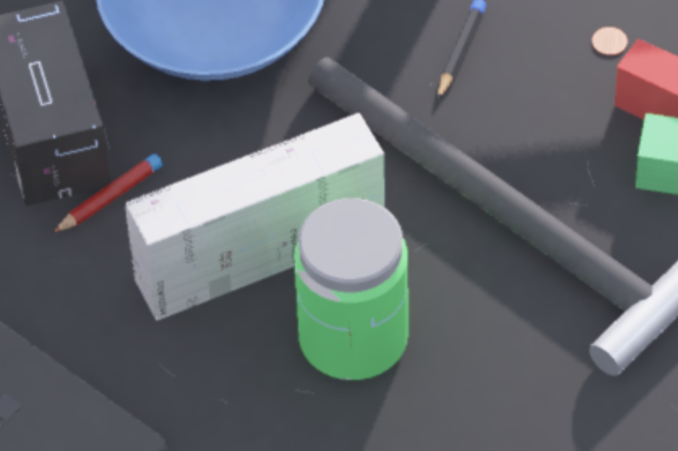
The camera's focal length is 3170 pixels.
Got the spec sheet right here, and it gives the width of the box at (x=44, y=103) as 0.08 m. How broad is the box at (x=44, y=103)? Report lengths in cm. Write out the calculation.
Physical span = 8.0 cm (your figure)
No estimate is needed, so the answer is 8.0 cm.
